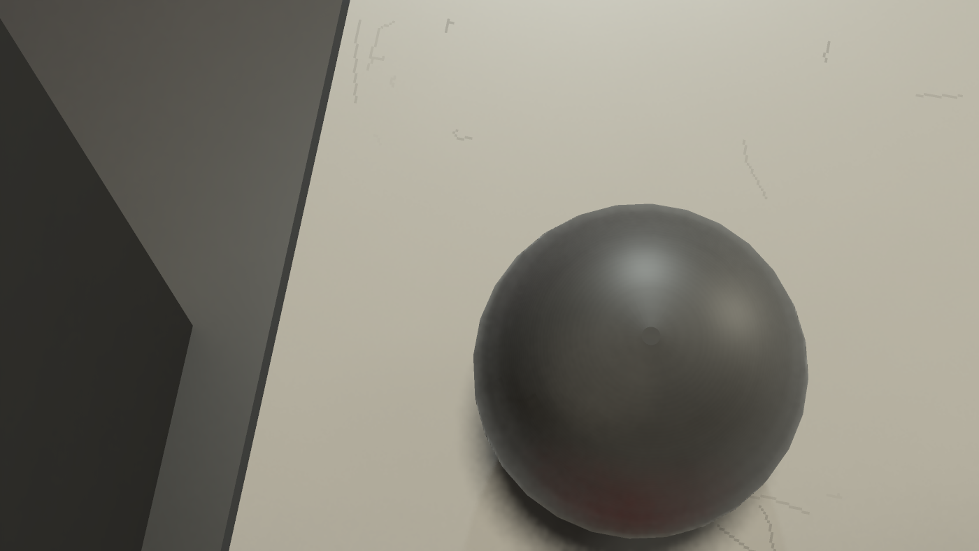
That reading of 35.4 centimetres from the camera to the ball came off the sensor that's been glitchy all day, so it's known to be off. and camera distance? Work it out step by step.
Actual size ≈ 6.5 cm
Edges: (494, 450), (786, 291)
Size in pixels = √((786 - 494)² + (450 - 291)²) = 332 px
Focal length ≈ 2210 px
Depth = focal length × actual size / size in pixels = 2210 × 6.5 / 332 = 43.3 cm
